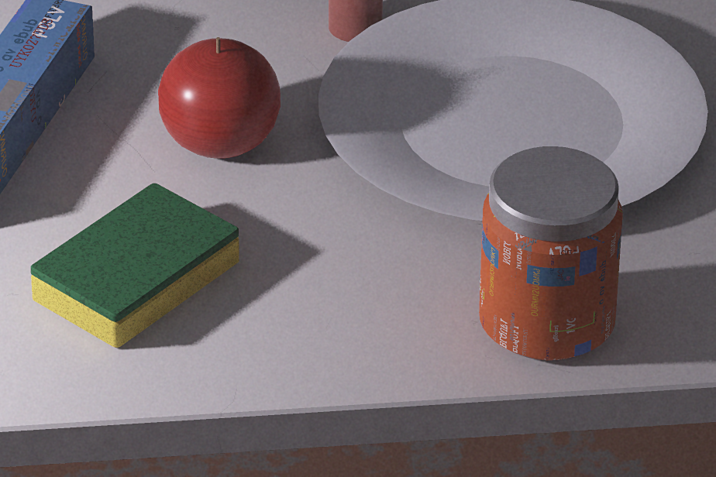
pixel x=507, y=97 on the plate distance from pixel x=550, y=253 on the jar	0.26 m.
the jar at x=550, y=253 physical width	0.08 m.
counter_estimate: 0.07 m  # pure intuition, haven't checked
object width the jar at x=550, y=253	0.08 m.
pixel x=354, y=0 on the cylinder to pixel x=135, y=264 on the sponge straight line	0.29 m.
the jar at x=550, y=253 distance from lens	1.92 m.
